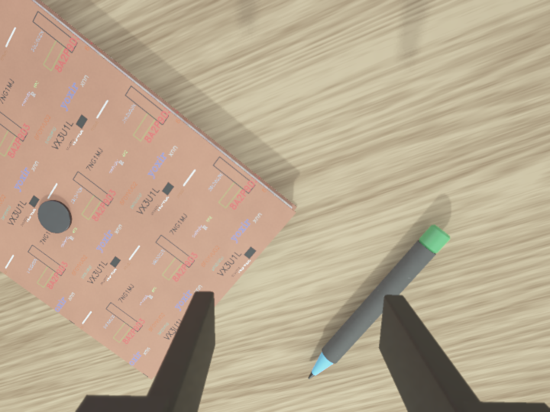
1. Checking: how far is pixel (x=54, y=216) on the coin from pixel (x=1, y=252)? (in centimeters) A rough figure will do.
4
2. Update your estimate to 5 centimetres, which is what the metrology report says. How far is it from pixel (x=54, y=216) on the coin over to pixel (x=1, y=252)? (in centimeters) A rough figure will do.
5
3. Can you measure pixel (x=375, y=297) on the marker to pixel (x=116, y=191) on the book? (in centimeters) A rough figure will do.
16
